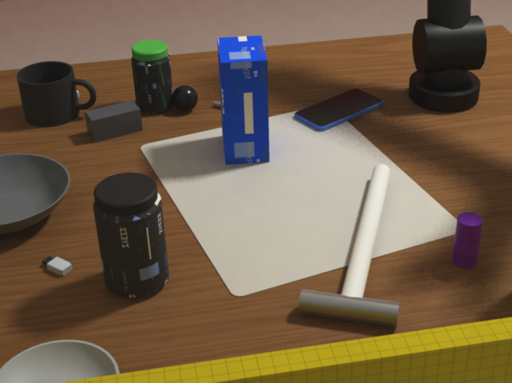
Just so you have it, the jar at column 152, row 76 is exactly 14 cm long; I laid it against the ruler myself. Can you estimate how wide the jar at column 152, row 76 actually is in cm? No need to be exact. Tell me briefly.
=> 7 cm
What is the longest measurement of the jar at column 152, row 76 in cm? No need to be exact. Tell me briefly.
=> 14 cm, going by the figure you gave.
